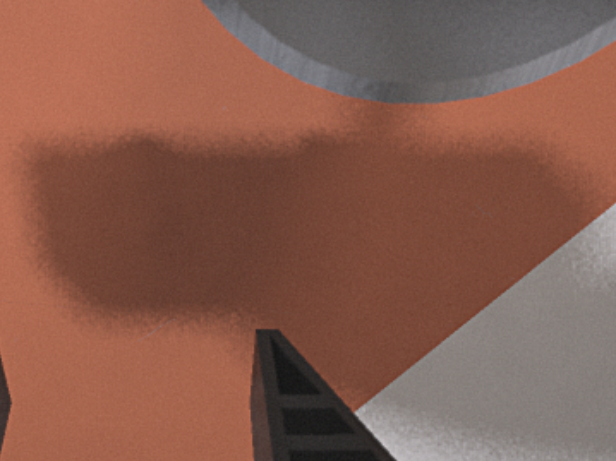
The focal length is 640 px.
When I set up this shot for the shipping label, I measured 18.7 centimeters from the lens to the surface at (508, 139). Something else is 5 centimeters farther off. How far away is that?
23.7 centimeters
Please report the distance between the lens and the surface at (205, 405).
24.7 centimeters
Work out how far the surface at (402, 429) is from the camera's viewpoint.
27.2 centimeters
